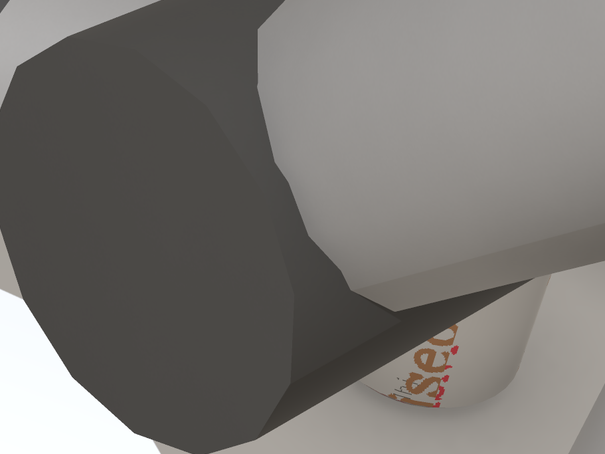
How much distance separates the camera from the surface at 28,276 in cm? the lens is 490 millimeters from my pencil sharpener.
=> 53.7 cm
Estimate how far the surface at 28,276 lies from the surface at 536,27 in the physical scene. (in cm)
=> 18.6 cm
